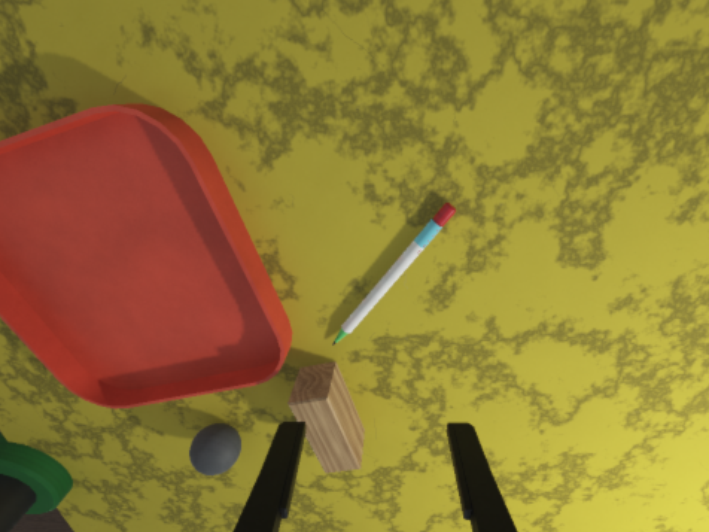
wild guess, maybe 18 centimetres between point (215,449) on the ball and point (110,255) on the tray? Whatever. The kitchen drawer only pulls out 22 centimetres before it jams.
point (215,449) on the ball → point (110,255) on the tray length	16 centimetres
